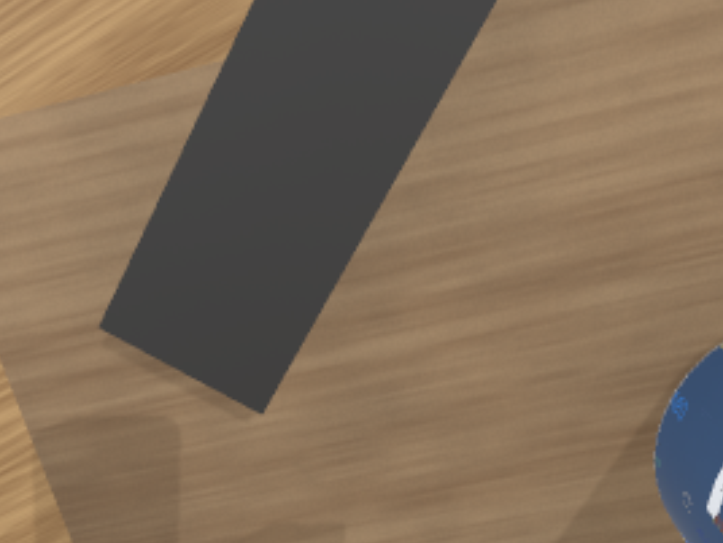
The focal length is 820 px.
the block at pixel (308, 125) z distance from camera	177mm
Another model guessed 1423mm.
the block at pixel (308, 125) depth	177mm
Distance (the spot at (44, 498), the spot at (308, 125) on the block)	132mm
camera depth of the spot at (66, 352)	217mm
